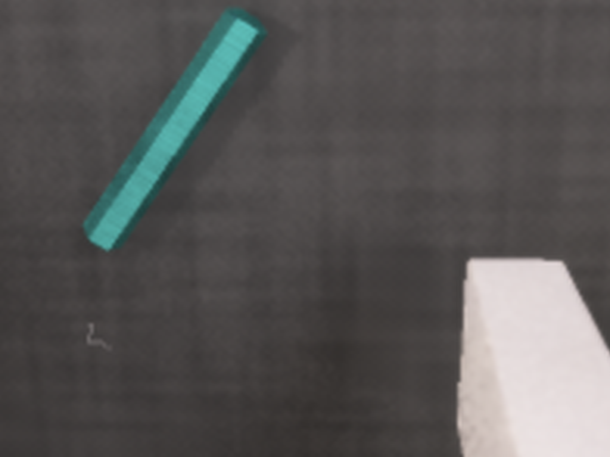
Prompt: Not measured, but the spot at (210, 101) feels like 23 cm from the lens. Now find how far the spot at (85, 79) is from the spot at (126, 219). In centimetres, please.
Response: 2.1cm.

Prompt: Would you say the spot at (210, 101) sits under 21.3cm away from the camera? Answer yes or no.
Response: Yes.

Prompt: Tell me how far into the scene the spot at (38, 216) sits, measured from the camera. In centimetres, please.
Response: 18.9cm.

